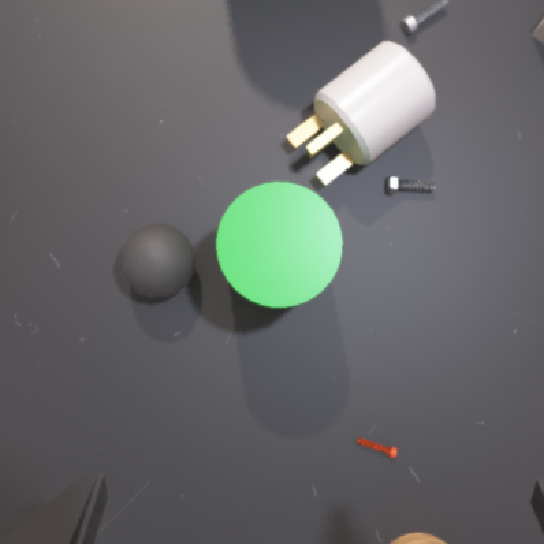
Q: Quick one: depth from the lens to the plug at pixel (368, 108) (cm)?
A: roughly 27.1cm
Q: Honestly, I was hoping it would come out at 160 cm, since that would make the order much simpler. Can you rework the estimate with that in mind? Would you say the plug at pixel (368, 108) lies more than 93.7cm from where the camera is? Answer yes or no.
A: no
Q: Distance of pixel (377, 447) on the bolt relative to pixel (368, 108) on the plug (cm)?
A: roughly 15.2cm
